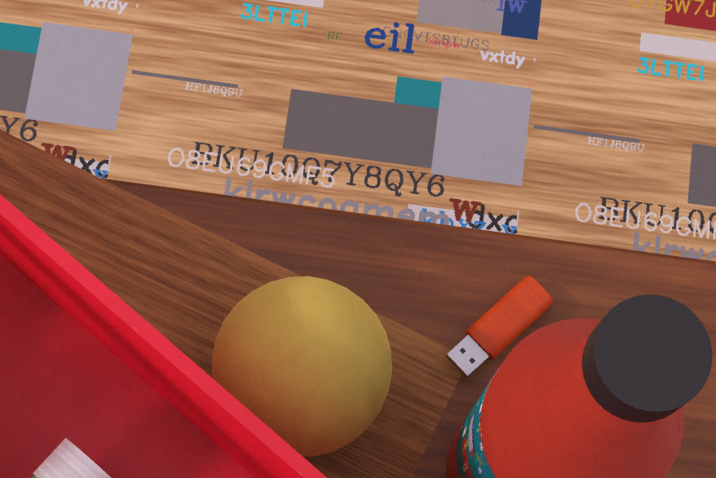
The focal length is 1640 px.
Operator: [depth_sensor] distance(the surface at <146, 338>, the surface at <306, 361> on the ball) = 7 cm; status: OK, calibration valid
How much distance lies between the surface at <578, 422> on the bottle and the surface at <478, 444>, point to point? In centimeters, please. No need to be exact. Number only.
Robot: 8
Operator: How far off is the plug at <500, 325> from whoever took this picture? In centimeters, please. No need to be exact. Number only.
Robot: 60
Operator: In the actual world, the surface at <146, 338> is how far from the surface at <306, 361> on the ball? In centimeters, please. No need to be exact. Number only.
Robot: 7
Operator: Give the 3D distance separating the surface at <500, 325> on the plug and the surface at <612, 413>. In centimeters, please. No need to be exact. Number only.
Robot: 20
